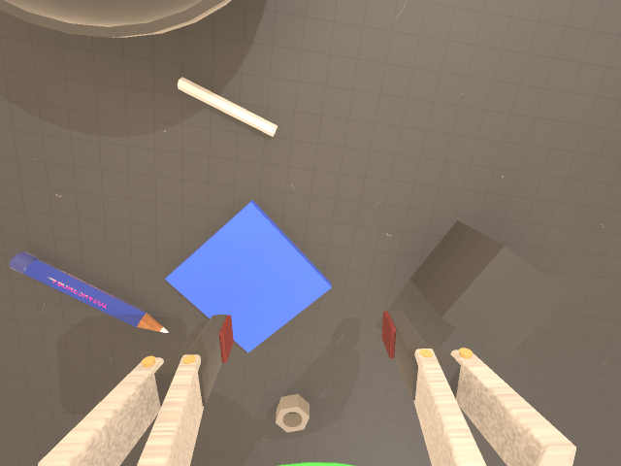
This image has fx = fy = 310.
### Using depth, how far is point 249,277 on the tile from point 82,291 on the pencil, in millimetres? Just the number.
90

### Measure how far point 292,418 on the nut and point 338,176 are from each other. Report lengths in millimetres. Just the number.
160

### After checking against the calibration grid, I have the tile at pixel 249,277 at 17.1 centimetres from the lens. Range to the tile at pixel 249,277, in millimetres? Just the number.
171

